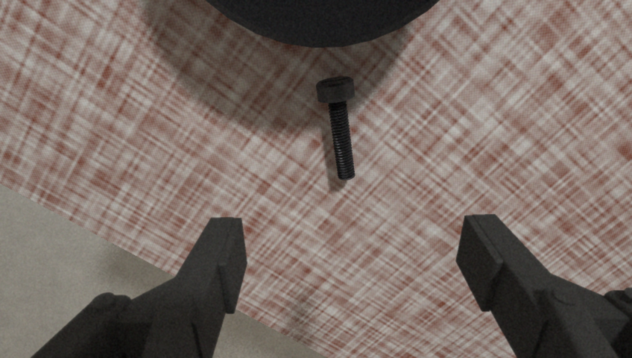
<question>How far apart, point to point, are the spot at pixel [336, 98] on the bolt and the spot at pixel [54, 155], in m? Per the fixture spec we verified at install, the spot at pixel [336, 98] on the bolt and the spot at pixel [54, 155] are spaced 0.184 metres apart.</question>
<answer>0.184 metres.</answer>
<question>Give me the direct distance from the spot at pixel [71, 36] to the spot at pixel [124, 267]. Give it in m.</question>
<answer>Roughly 1.013 metres.</answer>
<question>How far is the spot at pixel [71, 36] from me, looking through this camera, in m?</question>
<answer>Roughly 0.203 metres.</answer>
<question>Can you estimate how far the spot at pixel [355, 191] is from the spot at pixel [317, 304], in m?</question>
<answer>Roughly 0.105 metres.</answer>
